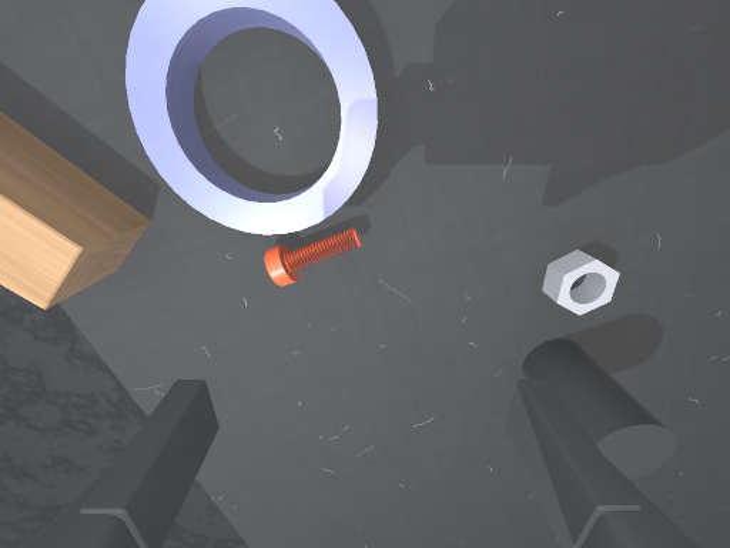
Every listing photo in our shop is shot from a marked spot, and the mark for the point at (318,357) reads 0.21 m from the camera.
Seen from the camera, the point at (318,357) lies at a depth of 0.21 m.
